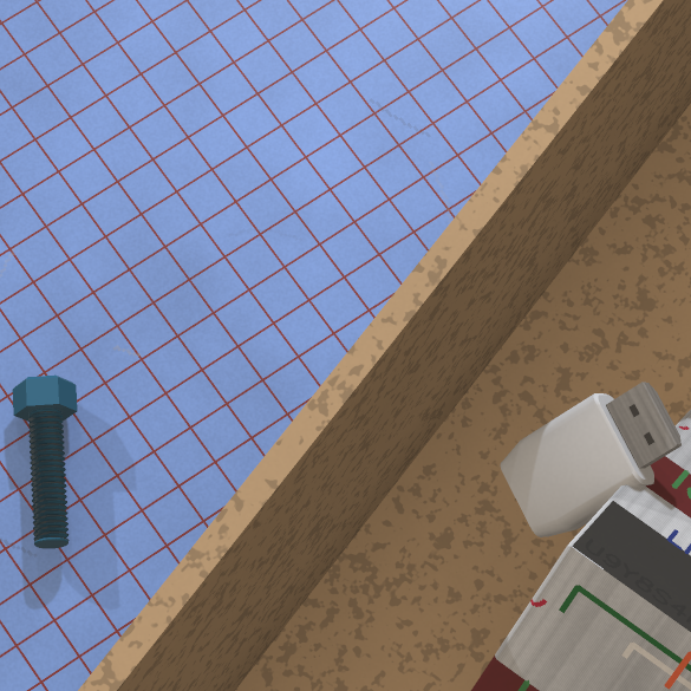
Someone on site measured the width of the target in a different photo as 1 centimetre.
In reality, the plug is 1.8 centimetres wide.
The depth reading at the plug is 47.5 centimetres.
